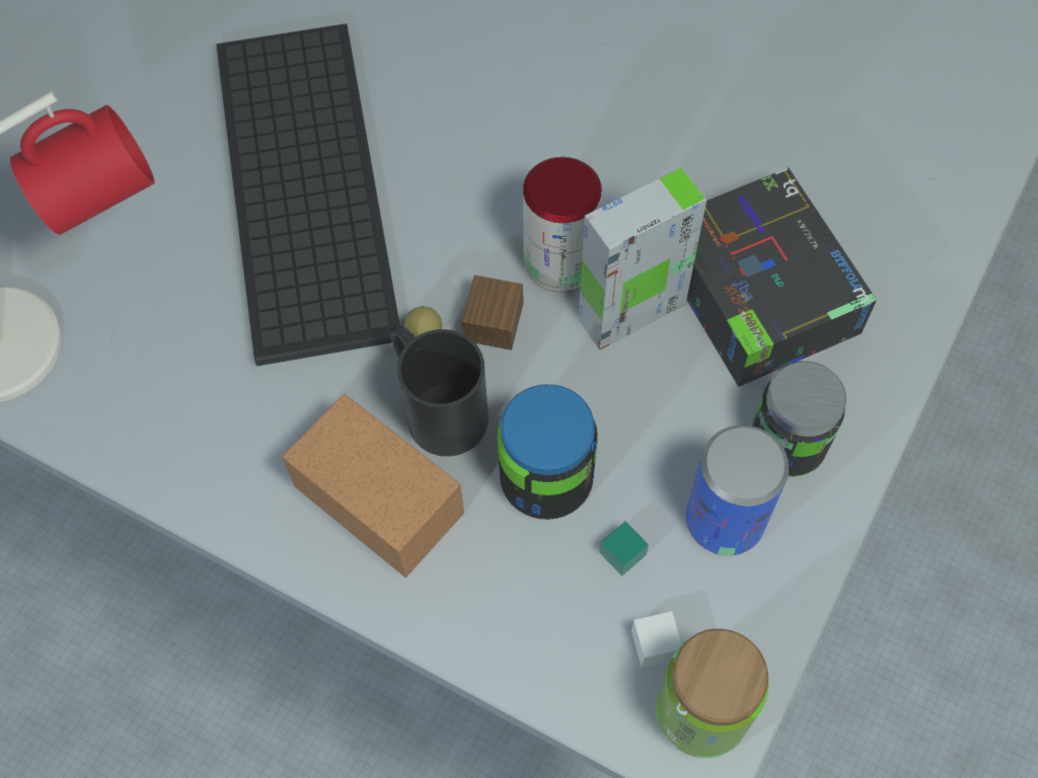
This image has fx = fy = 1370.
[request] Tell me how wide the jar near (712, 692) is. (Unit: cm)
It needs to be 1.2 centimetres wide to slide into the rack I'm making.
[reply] It's about 6.8 centimetres across.
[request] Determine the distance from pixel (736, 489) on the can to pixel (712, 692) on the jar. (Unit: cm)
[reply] Just about 15.3 centimetres.
